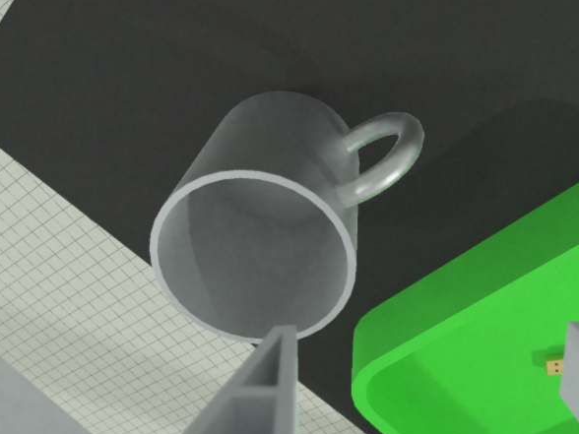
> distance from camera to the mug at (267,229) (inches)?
It's roughly 11.9 inches from the lens.
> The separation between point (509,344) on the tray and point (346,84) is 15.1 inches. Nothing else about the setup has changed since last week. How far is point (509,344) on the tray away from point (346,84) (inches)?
Based on your figure, 15.1 inches.
